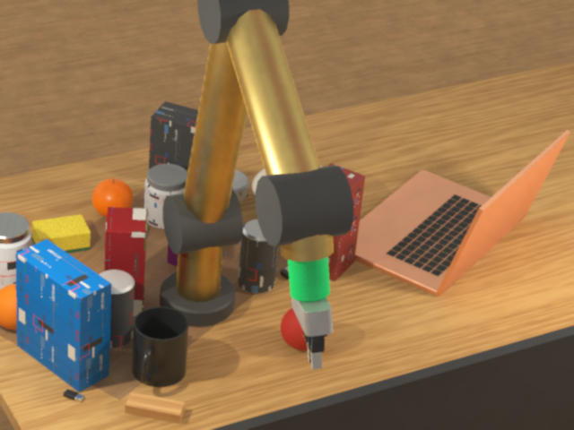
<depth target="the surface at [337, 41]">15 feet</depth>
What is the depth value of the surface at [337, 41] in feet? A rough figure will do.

The surface at [337, 41] is at a depth of 15 feet.

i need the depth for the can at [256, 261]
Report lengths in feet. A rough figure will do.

The can at [256, 261] has a depth from the camera of 9 feet.

